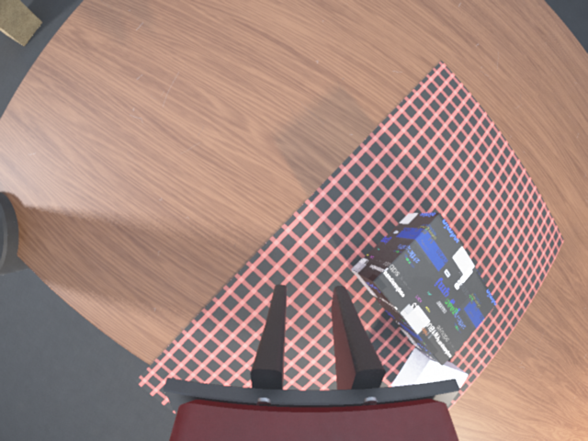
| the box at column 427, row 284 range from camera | 0.202m |
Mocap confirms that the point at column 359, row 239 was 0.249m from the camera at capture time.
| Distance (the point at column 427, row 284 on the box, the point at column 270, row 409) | 0.161m |
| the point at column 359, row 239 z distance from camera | 0.249m |
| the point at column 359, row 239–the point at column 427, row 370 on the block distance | 0.135m |
